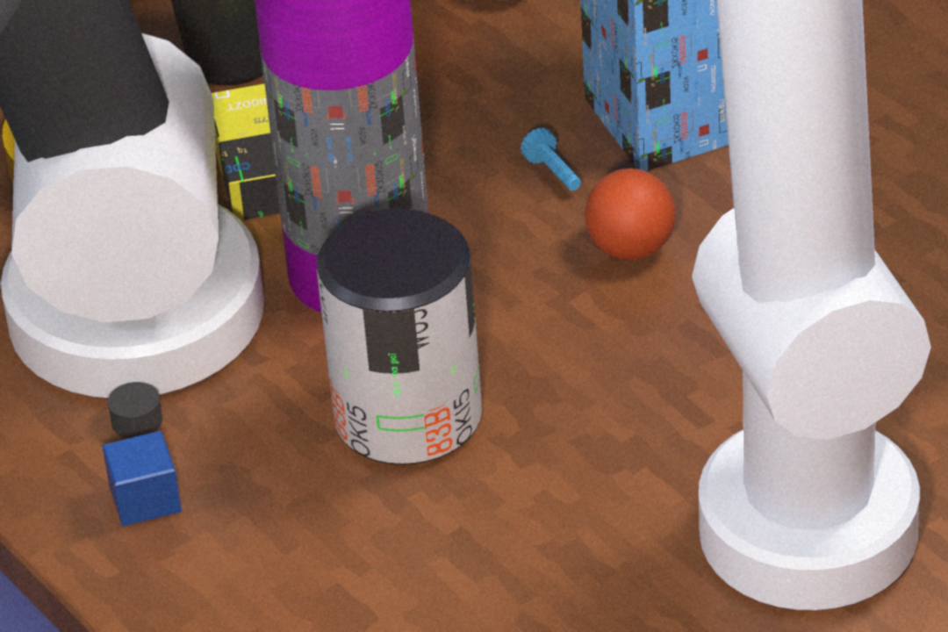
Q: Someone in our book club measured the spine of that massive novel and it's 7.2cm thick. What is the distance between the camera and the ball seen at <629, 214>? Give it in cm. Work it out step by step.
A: True size ≈ 4.7 cm
Edge pixels: (585, 214), (675, 214)
Apparent size = 675 − 585 = 90 px
Focal length ≈ 3680 px
Distance from the camera = focal length × true size ÷ apparent size = 3680 × 4.7 ÷ 90 = 192.2 cm
